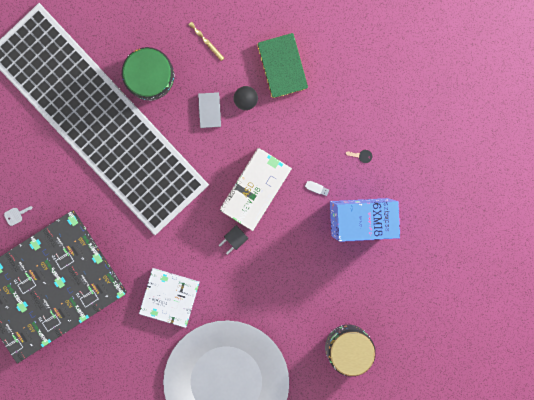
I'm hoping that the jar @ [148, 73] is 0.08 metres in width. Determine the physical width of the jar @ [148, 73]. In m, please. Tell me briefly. Looks like 0.09 metres.
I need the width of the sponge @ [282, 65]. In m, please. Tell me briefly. 0.06 metres, roughly.
